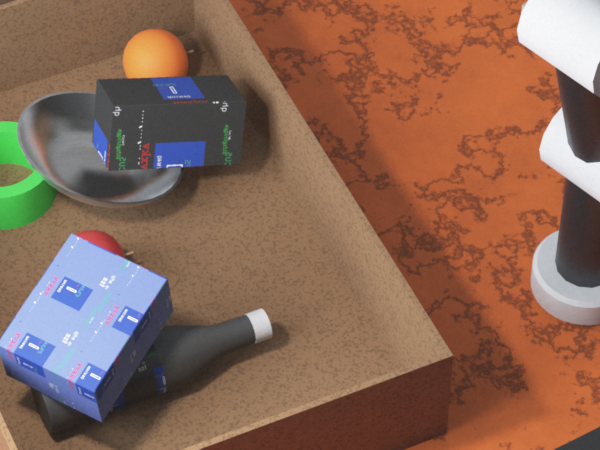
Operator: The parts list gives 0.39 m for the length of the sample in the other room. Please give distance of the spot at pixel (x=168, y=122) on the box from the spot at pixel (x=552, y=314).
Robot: ~0.42 m
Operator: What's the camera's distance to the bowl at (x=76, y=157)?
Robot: ~2.38 m
